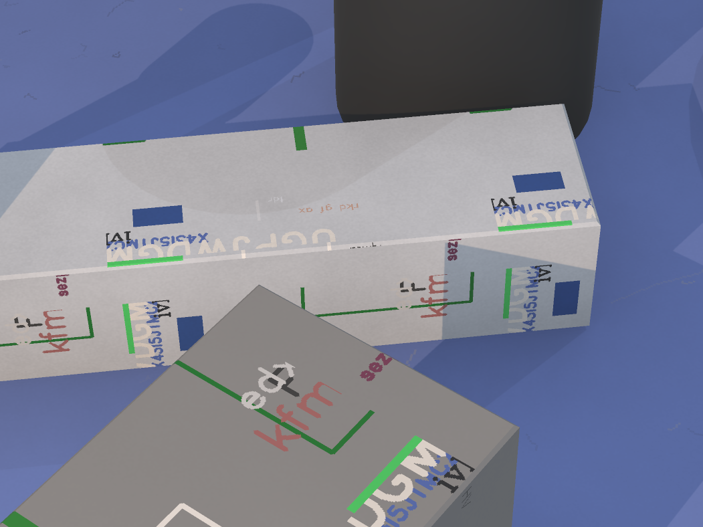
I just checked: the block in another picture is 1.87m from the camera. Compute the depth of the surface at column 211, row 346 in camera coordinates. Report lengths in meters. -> 0.38
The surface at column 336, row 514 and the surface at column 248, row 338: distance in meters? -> 0.05
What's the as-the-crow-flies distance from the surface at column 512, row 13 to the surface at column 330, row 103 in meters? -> 0.08
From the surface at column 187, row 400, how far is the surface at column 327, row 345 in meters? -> 0.03
